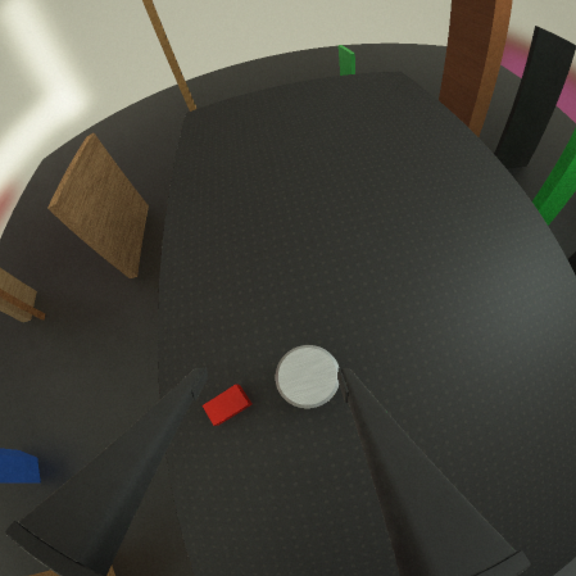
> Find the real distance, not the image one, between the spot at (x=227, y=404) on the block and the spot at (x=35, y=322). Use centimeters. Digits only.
246.6
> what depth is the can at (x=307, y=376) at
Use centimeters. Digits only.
29.1
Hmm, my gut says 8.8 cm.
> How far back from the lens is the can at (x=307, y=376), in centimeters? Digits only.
29.1
